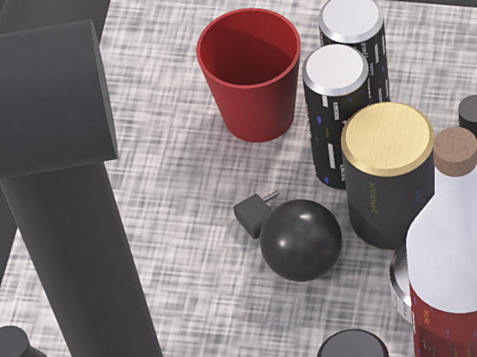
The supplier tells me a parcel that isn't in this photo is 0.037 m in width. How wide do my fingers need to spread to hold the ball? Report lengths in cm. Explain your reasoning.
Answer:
Distance ~ 174.6 cm
Opposite edges: (266, 217), (334, 263)
Span in pixels = sqrt((334 - 266)**2 + (263 - 217)**2) = 82 px
Focal length ~ 2190 px
True span = distance * span in pixels / focal length = 174.6 * 82 / 2190 = 6.5 cm
